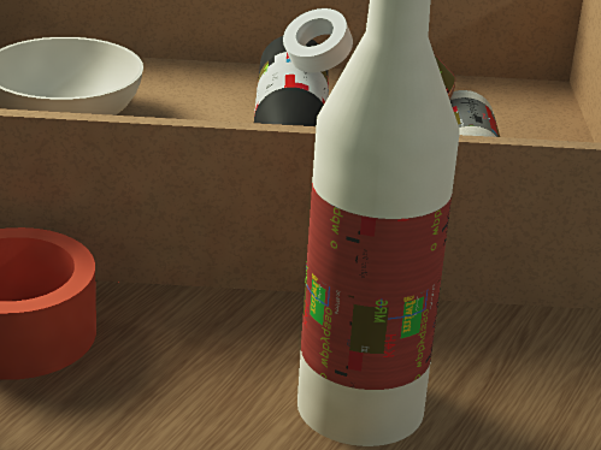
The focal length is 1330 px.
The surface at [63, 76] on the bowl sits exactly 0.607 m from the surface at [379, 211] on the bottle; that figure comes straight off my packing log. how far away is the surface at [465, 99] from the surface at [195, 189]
It comes to 0.328 m.
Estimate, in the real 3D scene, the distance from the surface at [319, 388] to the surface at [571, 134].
I get 0.537 m.
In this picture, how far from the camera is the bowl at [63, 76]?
Depth: 1.296 m.
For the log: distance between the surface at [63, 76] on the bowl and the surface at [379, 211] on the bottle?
It's 0.607 m, as stated.
